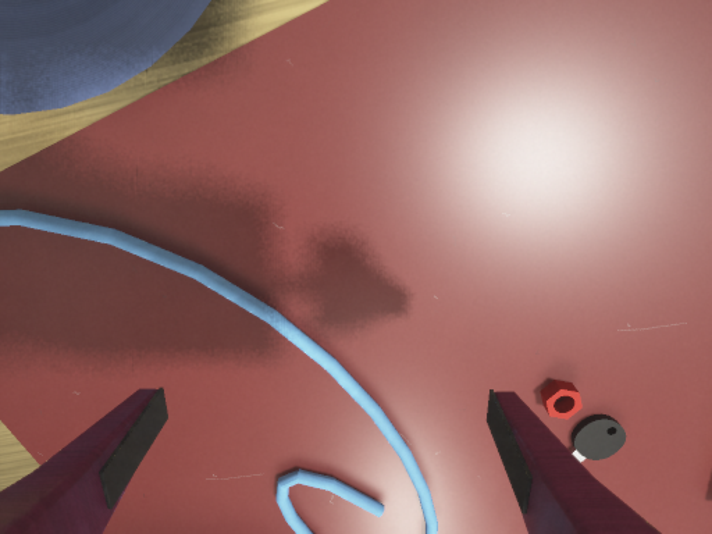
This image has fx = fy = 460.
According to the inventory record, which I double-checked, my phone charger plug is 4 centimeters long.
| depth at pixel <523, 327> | 17 centimeters |
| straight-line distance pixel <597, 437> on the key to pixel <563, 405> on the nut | 2 centimeters |
